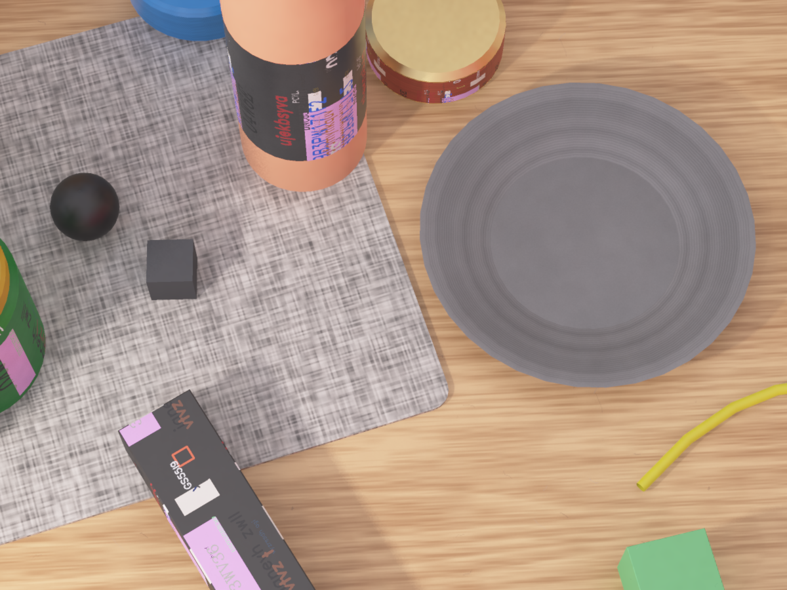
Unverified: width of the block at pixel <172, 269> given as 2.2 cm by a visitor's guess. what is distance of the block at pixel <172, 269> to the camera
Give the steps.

Real span ≈ 2.9 cm
Opposite edges: (146, 269), (197, 269)
Span in the image = 197 - 146 = 51 px
Focal length ≈ 1830 px
Depth = focal length × real span / span in the image = 1830 × 2.9 / 51 = 104.1 cm
